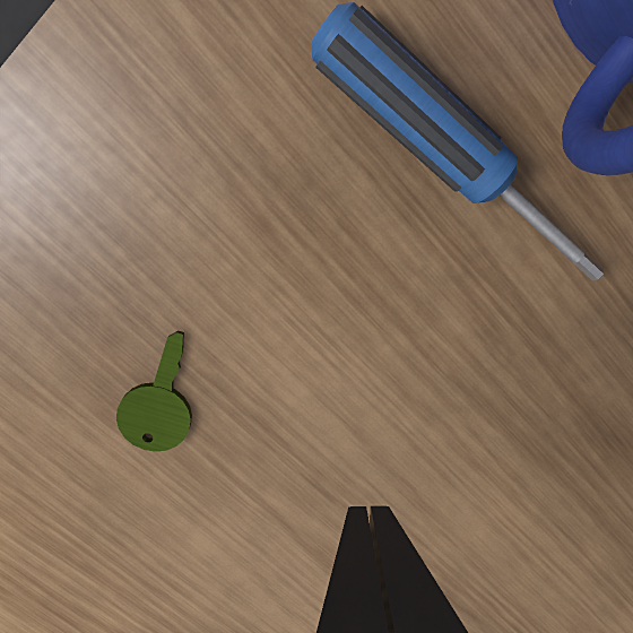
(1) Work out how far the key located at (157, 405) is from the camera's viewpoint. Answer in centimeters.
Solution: 19.2cm.
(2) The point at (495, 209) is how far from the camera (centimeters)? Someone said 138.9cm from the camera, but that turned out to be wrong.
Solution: 17.6cm.
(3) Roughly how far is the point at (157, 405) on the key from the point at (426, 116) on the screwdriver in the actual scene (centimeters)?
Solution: 13.3cm.
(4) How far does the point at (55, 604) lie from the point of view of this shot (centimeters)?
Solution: 22.4cm.
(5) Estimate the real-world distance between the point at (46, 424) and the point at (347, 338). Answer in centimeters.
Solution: 11.7cm.
